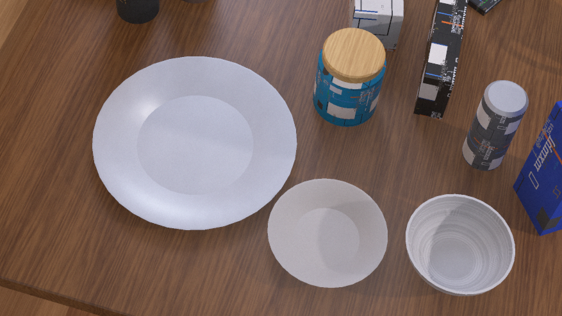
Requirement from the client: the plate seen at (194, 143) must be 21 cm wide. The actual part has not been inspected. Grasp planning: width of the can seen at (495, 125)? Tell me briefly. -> About 5.1 cm across.
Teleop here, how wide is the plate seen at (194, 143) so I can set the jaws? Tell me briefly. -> Something like 25.6 cm.
